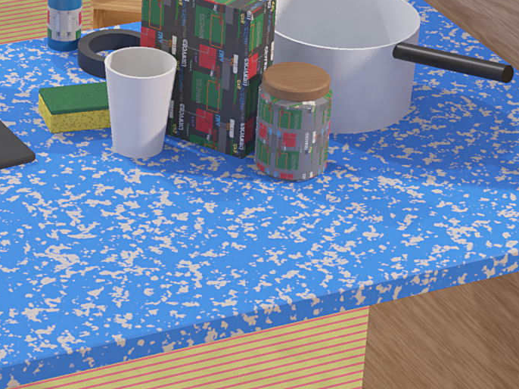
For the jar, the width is 0.3 ft.
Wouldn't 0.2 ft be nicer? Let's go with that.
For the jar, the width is 0.3 ft.
